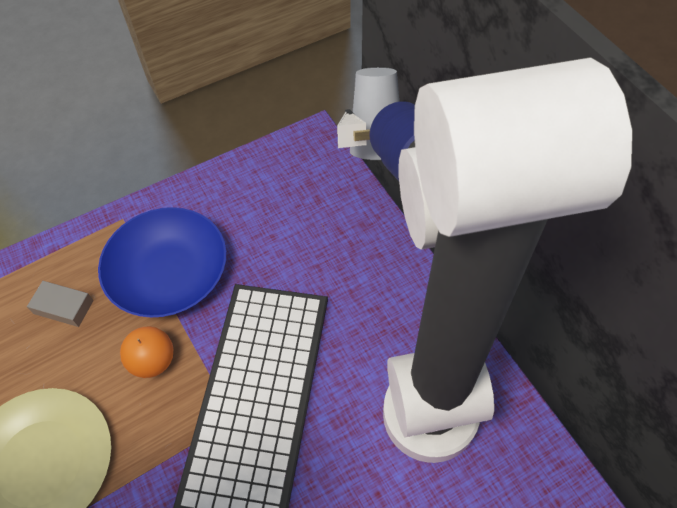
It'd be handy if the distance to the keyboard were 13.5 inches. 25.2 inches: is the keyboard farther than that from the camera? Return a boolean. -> true
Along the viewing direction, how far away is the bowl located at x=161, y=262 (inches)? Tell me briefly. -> 36.3 inches, roughly.
